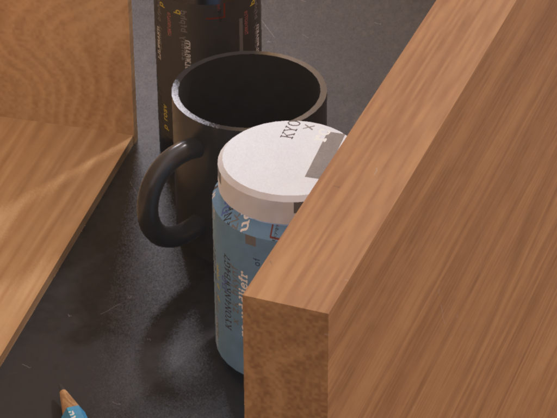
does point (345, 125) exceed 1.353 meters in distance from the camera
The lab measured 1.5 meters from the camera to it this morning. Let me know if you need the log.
yes
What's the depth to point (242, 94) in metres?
about 1.404 meters
